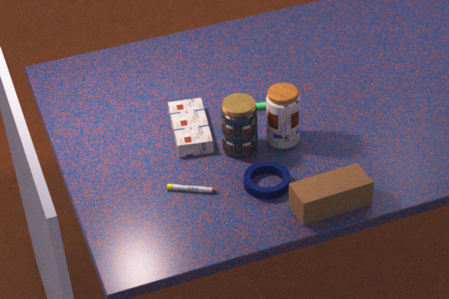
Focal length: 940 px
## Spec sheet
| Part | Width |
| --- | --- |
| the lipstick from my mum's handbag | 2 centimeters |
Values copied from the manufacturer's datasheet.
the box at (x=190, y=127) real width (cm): 9
